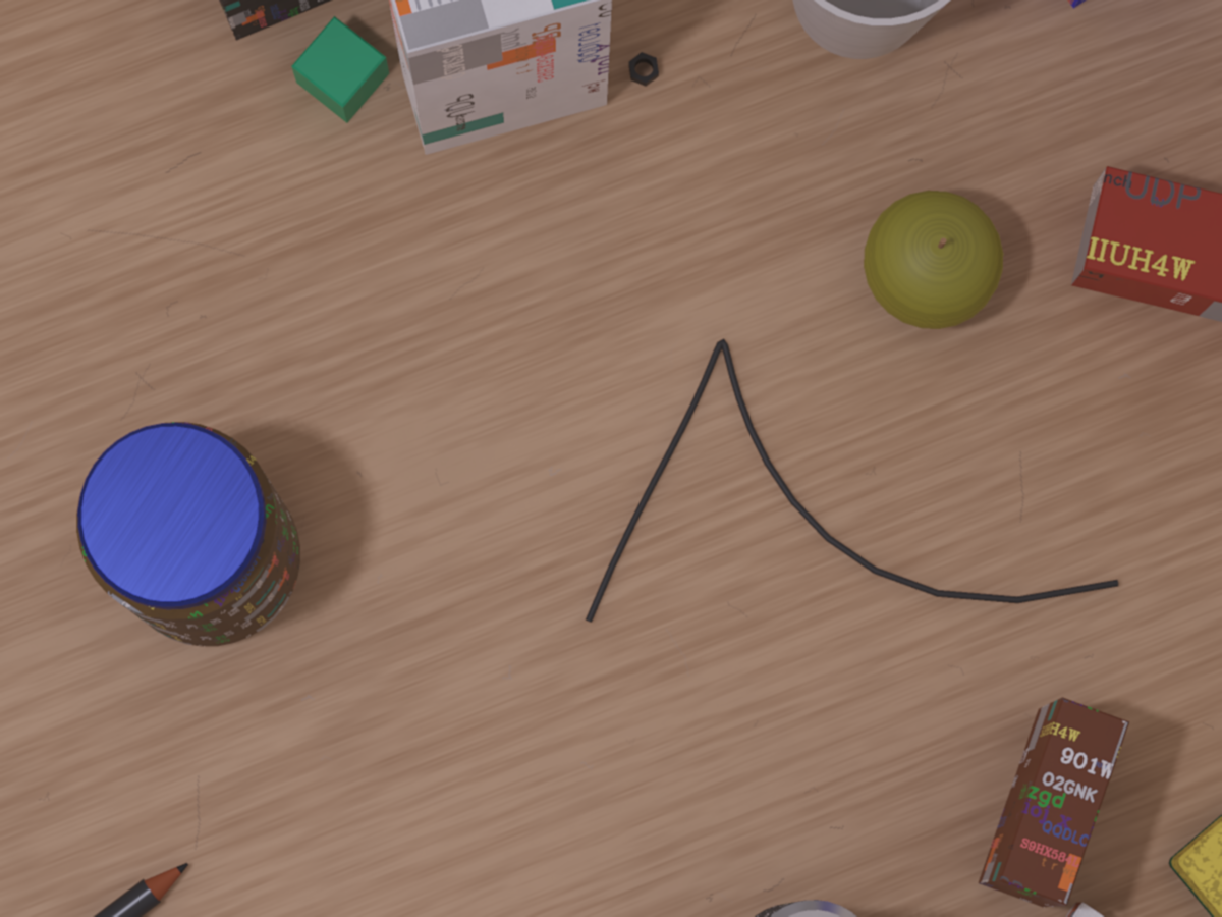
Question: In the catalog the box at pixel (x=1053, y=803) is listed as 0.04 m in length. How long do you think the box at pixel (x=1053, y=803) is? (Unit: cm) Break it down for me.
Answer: True size ≈ 4.0 cm (given)
So the length is 4.0 cm.
